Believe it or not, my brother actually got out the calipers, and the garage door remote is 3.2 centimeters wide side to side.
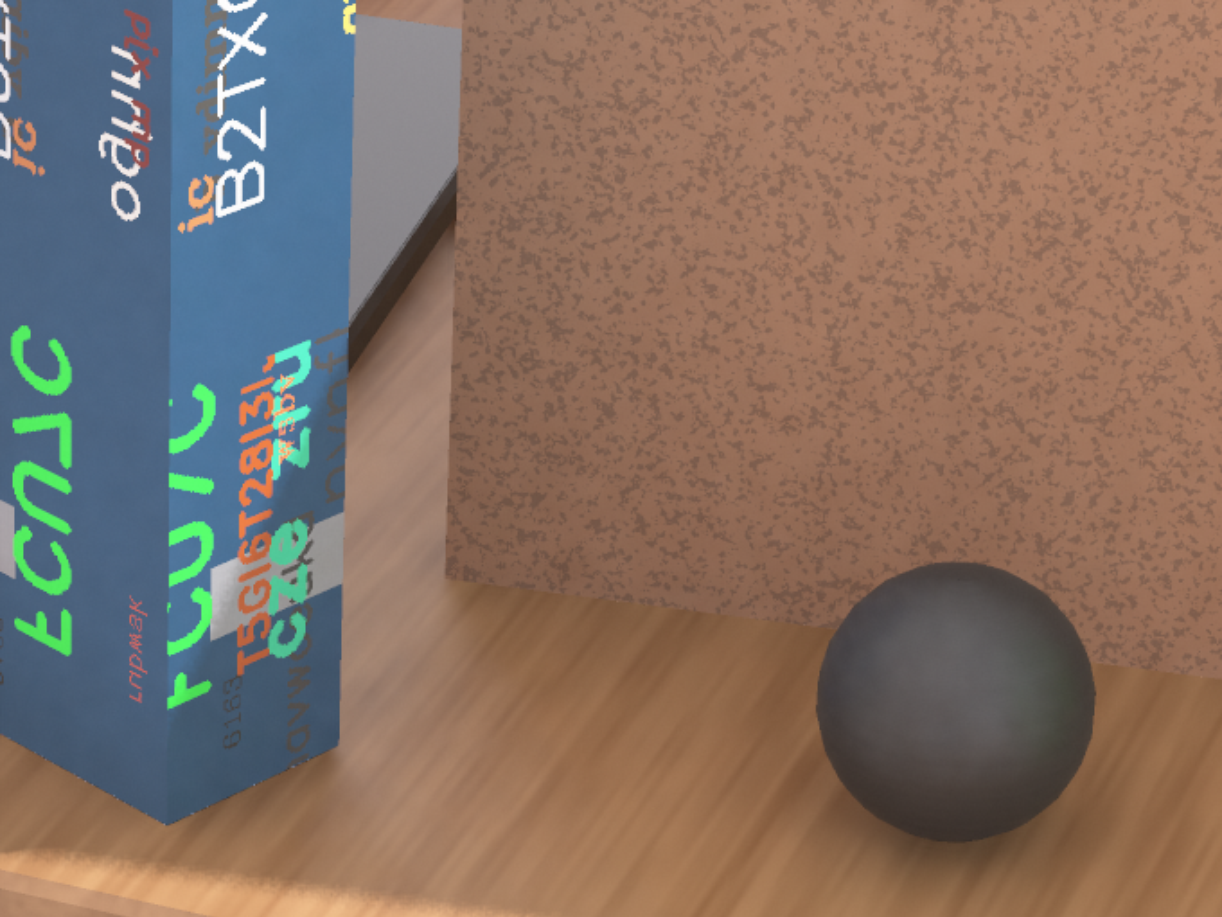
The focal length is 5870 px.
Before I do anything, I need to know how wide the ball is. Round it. Approximately 4 centimeters.
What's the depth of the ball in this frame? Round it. Approximately 88 centimeters.
